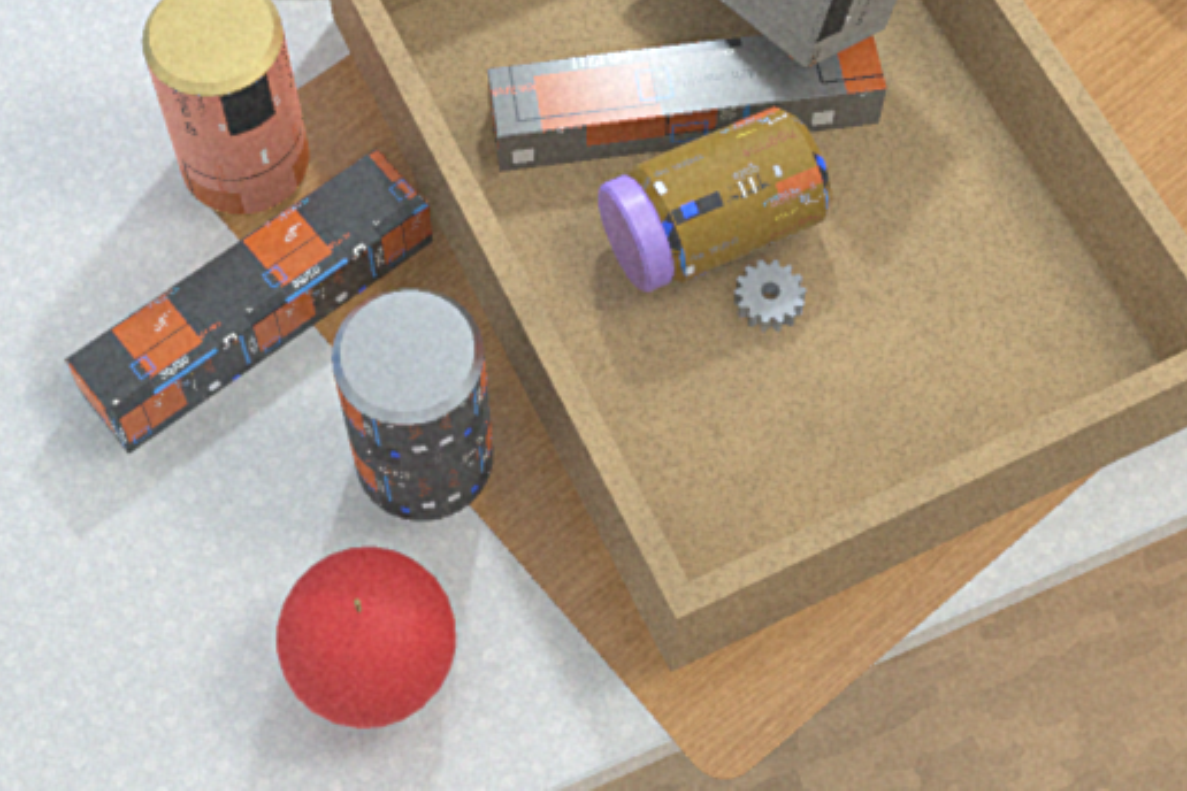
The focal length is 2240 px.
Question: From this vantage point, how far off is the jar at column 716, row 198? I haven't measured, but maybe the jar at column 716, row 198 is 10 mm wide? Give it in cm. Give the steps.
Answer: Physical span ≈ 5.9 cm
Edges: (692, 143), (739, 256)
Apparent span = √((739 - 692)² + (256 - 143)²) = 122 px
Distance from the camera = focal length × physical span / apparent span = 2240 × 5.9 / 122 = 108.3 cm
